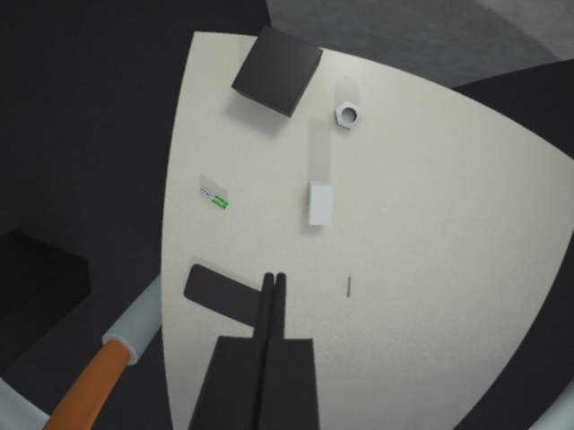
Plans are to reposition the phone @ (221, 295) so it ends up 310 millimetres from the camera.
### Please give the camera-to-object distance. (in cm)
41.1 centimetres

